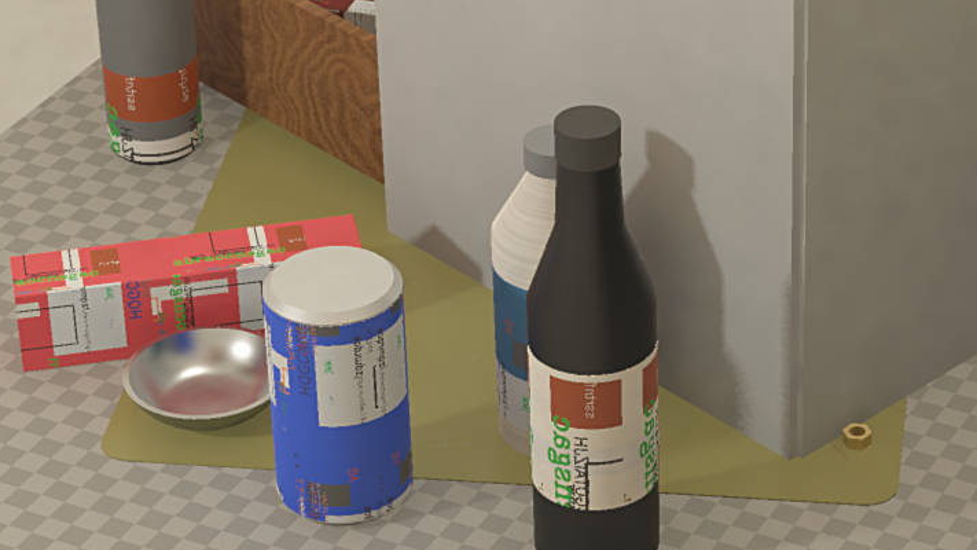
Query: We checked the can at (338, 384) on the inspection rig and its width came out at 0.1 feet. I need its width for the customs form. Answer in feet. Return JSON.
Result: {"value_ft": 0.1}
